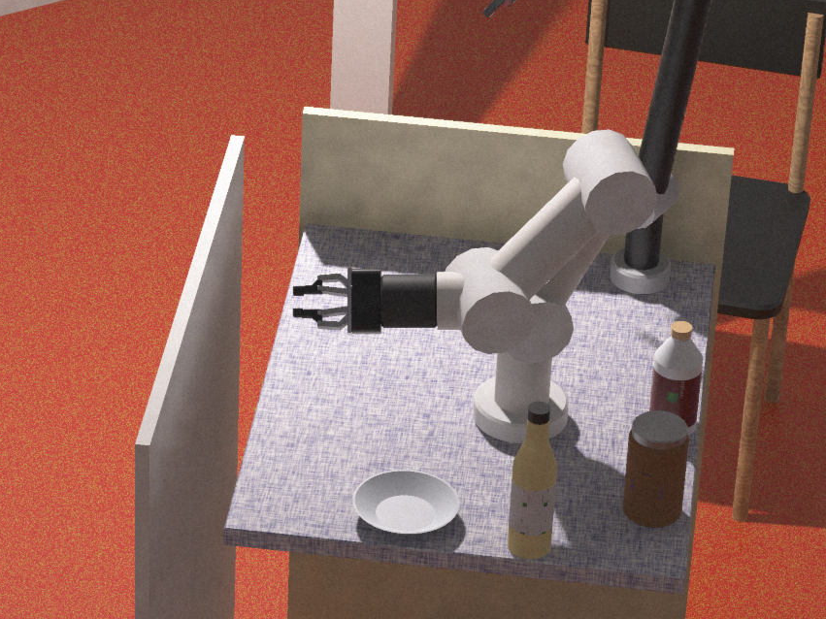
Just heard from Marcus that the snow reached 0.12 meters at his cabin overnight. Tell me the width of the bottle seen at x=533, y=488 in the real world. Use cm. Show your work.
Depth: about 506.6 cm
Endpoints: (511, 478), (555, 481)
Apparent size = sqrt((555 - 511)^2 + (481 - 478)^2) = 44 px
Focal length: about 3770 px
Real size = depth * apparent size / focal length = 506.6 * 44 / 3770 = 5.9 cm
